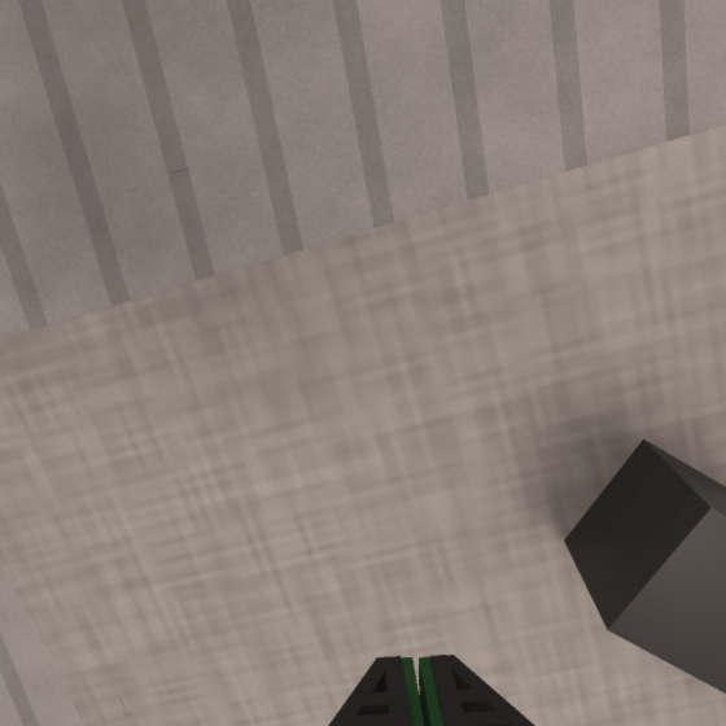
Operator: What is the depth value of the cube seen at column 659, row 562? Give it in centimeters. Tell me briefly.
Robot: Roughly 13.6 cm.
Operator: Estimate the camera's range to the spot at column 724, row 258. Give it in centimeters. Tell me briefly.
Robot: Around 15.1 cm.
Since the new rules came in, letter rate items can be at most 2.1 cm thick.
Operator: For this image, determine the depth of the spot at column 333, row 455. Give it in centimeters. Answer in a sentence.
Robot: It's about 17 cm away.
